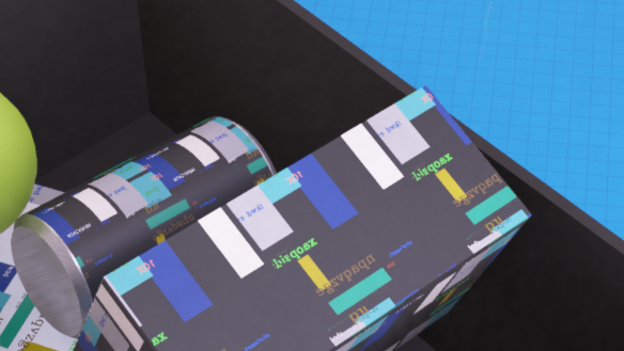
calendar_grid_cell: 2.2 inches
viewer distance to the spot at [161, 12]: 39.3 inches
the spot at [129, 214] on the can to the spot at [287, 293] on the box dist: 6.1 inches
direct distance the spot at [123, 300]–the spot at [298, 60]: 9.7 inches
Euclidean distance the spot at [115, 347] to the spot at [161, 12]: 12.7 inches
